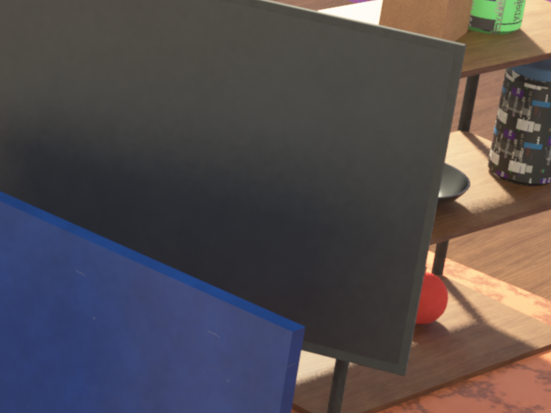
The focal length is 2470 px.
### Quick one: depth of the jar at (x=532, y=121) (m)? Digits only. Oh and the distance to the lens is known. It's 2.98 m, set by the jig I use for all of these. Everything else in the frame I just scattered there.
2.98

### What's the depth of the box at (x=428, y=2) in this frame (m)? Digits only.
2.77

